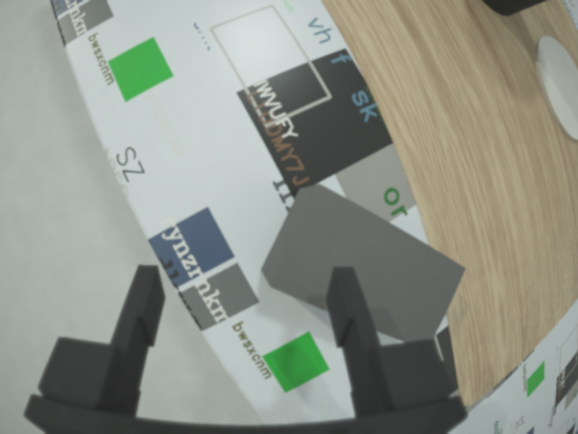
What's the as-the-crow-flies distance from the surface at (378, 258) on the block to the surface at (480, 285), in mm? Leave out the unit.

101

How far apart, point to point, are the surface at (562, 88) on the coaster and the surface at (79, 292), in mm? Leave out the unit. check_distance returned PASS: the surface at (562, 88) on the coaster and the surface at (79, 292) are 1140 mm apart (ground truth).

1140

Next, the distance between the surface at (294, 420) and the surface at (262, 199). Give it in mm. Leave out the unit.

125

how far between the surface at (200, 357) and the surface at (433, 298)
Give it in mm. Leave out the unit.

916

